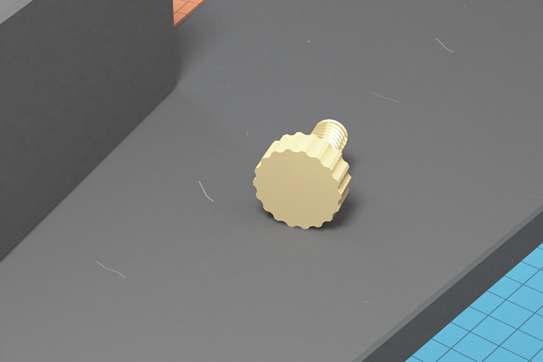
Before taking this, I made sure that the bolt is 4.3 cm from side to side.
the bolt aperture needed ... 4.3 cm.
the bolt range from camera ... 58 cm.
